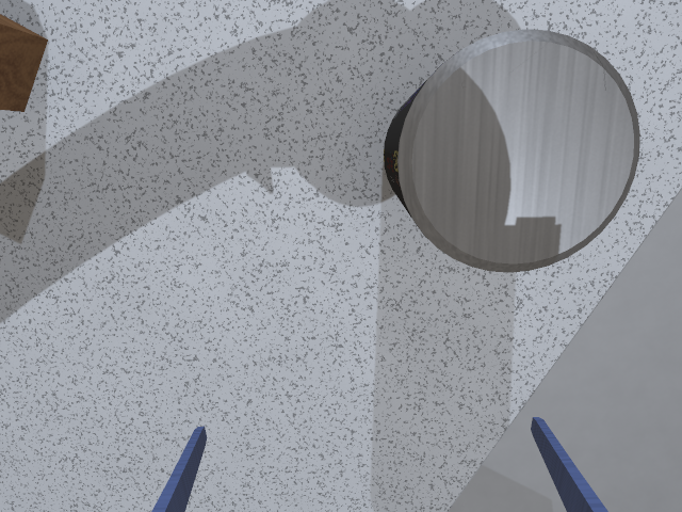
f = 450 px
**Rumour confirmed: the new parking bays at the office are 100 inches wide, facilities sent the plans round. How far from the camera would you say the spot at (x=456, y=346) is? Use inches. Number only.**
11

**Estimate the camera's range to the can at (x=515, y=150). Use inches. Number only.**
5

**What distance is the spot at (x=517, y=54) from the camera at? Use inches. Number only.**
5

